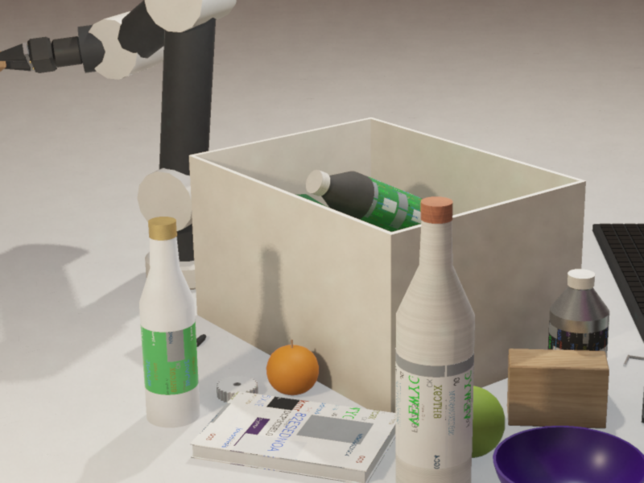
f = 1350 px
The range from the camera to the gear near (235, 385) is 5 ft.
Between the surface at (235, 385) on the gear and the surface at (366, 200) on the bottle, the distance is 1 ft.
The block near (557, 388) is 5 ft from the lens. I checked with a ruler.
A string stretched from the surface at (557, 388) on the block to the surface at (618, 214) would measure 3 ft.
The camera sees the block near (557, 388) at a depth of 5 ft.
